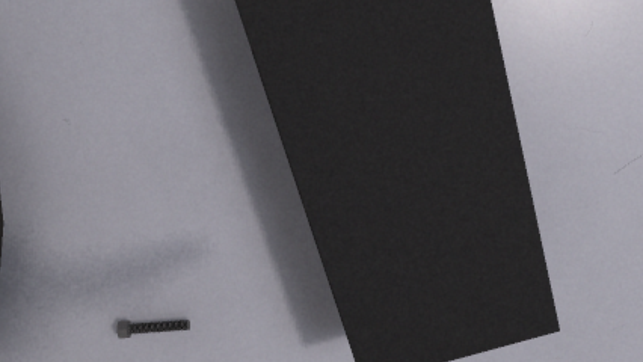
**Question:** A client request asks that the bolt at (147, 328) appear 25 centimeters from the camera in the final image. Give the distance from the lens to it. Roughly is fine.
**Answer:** 28 centimeters

